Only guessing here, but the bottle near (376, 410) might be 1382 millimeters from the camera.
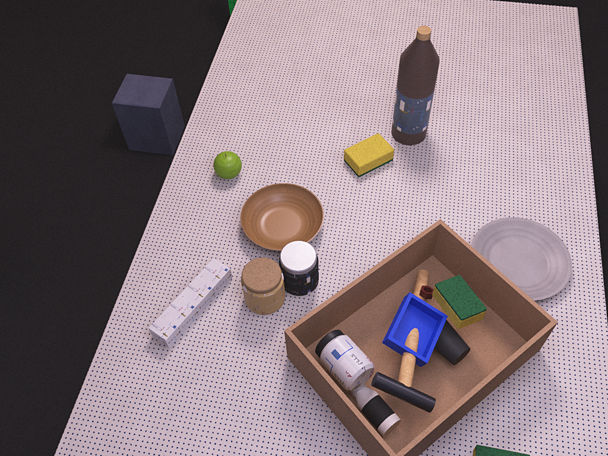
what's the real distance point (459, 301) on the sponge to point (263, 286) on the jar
About 374 millimeters apart.

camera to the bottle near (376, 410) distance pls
1153 millimeters.

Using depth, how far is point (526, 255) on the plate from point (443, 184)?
Around 255 millimeters.

